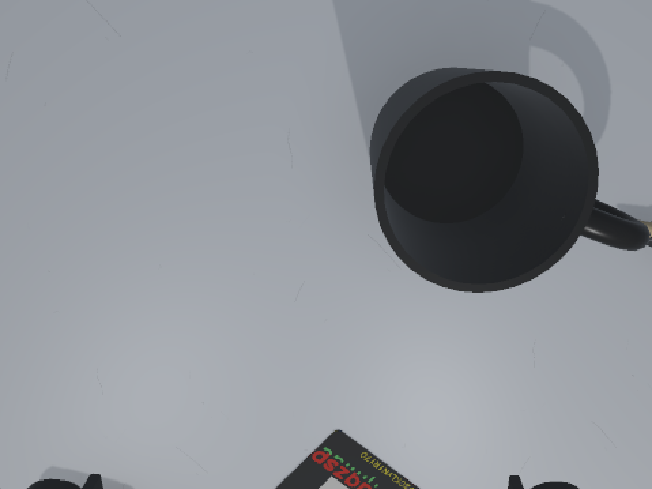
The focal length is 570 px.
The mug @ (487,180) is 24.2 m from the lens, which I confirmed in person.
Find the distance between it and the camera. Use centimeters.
That 24.2 m doesn't fit this picture. I'd estimate 24.2 cm.

